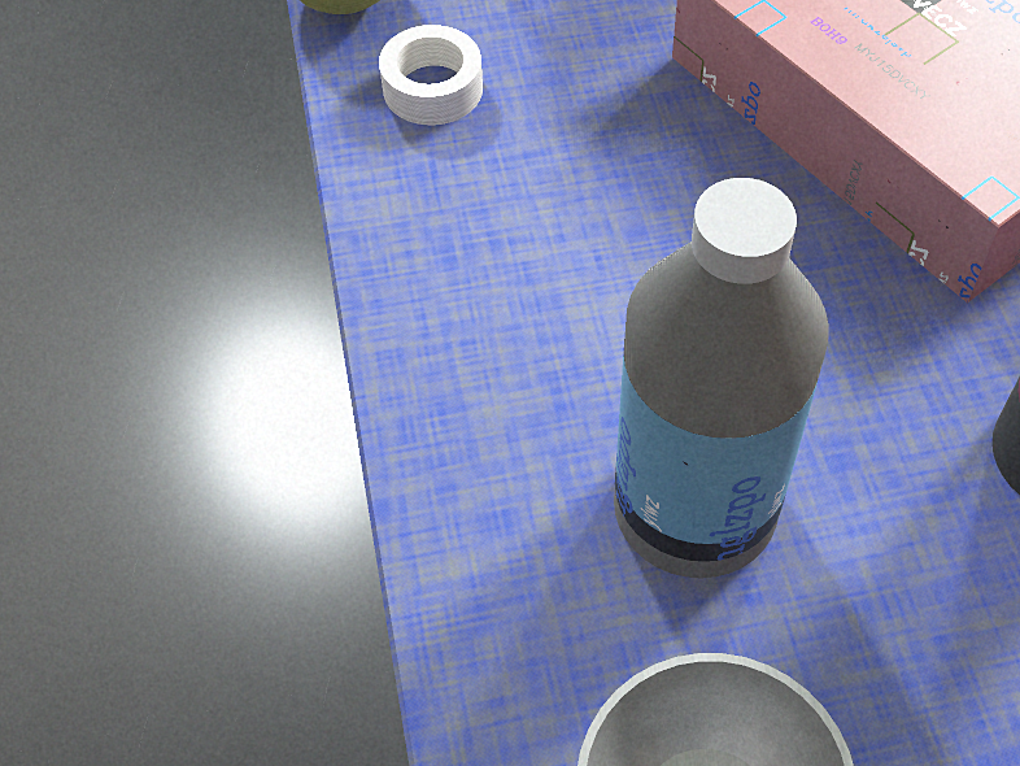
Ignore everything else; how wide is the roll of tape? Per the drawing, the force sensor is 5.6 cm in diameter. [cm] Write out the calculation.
Distance from the camera ≈ 65.4 cm
Endpoints: (380, 74), (482, 74)
Span in the image = 482 - 380 = 102 px
Focal length ≈ 1380 px
Actual span = distance from the camera · span in the image / focal length = 65.4 · 102 / 1380 = 4.8 cm
